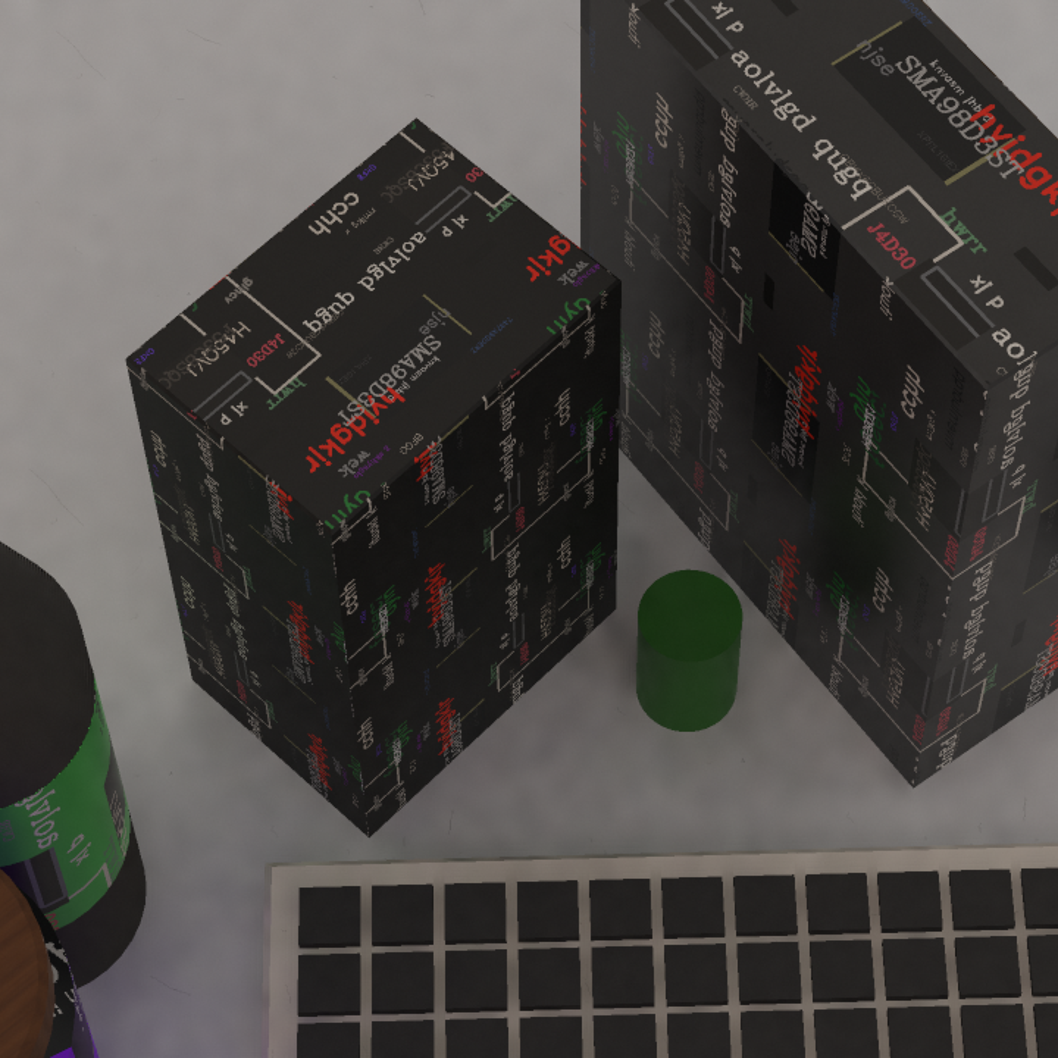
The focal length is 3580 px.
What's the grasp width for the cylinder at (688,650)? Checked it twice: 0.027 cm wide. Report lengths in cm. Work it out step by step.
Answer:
0.027 cm can't be right, so I'll go by the picture.
Depth ~ 94.9 cm
Edges: (638, 649), (738, 652)
Apparent size = sqrt((738 - 638)**2 + (652 - 649)**2) = 100 px
Real size = depth * apparent size / focal length = 94.9 * 100 / 3580 = 2.7 cm
